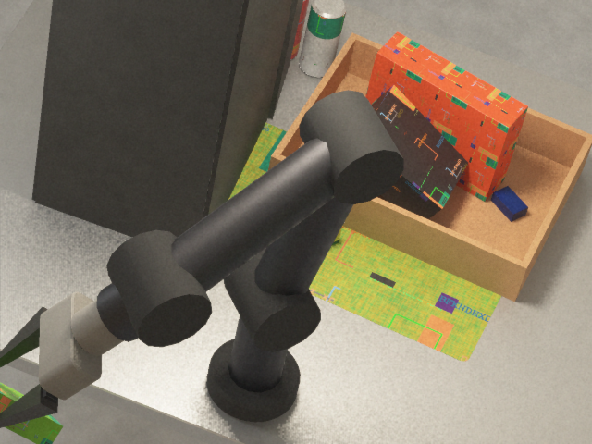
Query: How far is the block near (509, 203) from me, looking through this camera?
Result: 3.43 m
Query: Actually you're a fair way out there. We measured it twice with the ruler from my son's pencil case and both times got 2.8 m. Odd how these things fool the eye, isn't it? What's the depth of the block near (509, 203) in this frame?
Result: 2.8 m
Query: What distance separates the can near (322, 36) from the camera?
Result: 2.86 m
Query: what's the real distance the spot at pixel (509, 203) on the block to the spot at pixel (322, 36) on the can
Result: 0.31 m
